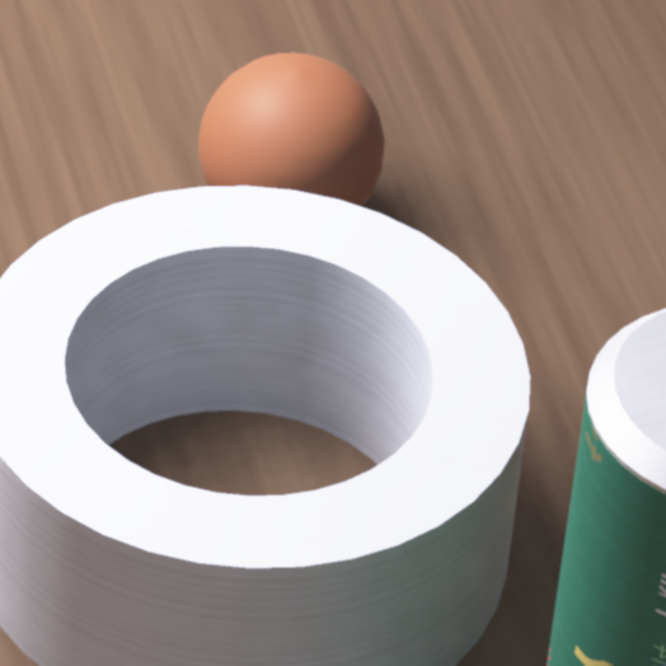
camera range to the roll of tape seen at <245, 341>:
85 cm.
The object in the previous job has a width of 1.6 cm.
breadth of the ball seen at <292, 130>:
4 cm.
